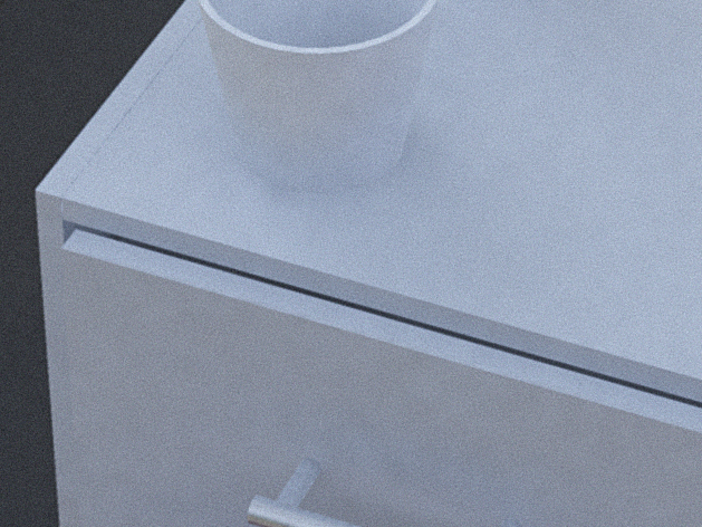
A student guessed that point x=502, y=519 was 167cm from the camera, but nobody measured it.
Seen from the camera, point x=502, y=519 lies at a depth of 151cm.
